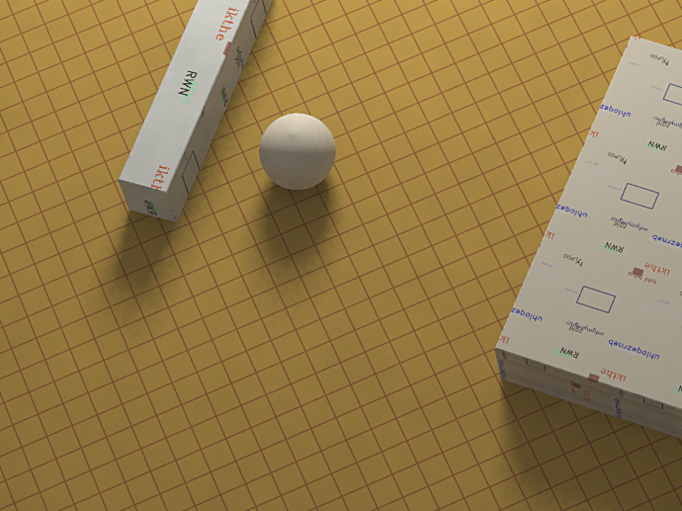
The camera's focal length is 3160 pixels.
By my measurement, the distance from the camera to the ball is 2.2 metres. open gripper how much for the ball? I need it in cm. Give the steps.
Depth = 220.0 cm (given)
Opposite edges: (259, 151), (335, 151)
Apparent size = 335 - 259 = 76 px
True size = depth * apparent size / focal length = 220.0 * 76 / 3160 = 5.3 cm
